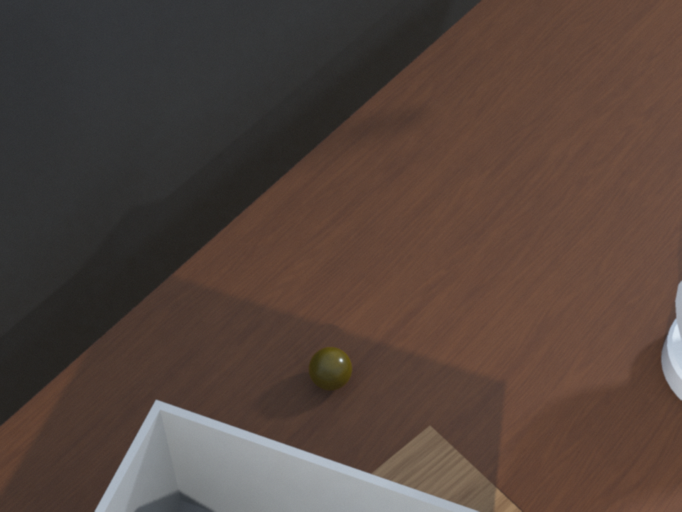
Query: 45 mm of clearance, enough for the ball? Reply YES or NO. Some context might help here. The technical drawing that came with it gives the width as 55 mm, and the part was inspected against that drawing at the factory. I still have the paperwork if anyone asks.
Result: NO
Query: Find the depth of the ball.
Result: 1557 mm
